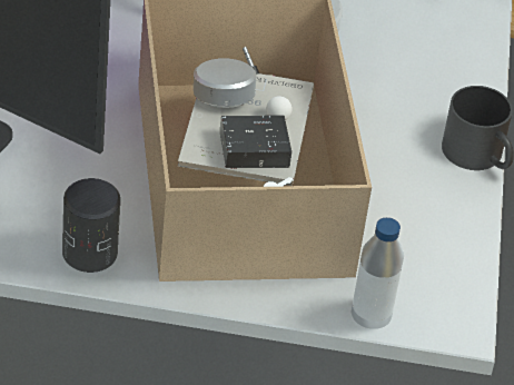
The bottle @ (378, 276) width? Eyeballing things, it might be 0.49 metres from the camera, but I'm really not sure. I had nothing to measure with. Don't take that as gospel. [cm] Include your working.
Depth ≈ 251.6 cm
Edges: (358, 269), (400, 276)
Size in the image = √((400 − 358)² + (276 − 269)²) = 43 px
Focal length ≈ 2000 px
Actual size = depth × size in the image ÷ focal length = 251.6 × 43 ÷ 2000 = 5.4 cm
